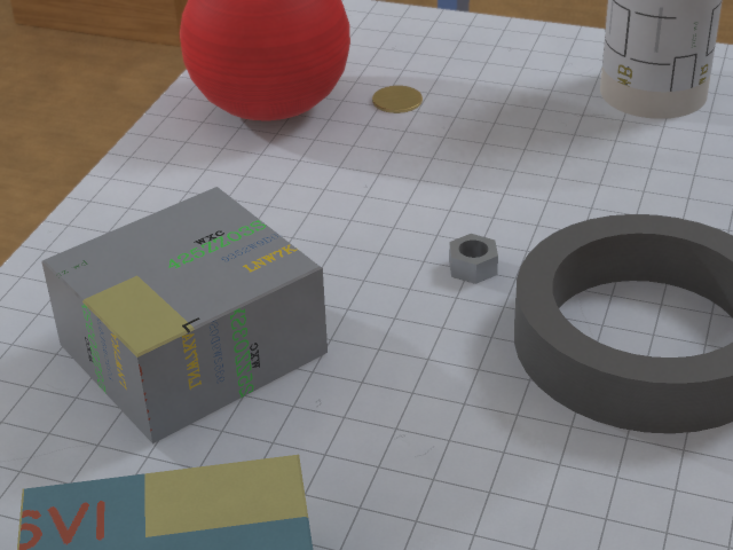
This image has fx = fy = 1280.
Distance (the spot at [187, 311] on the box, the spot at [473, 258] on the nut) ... 13.2 centimetres.
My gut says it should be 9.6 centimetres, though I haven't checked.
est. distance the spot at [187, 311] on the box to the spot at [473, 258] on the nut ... 13.2 centimetres.
